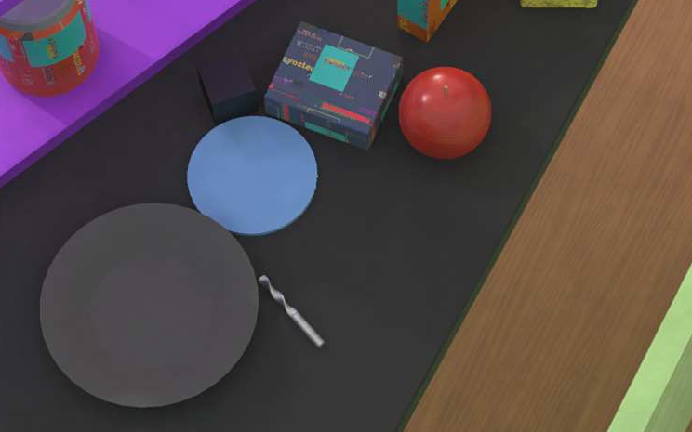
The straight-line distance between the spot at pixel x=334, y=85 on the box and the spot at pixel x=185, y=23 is 0.13 m.
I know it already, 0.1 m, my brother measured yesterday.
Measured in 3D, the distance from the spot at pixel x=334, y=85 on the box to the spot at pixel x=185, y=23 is 0.1 m.
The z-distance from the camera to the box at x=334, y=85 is 1.21 m.
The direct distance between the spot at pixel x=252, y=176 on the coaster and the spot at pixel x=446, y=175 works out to 0.11 m.
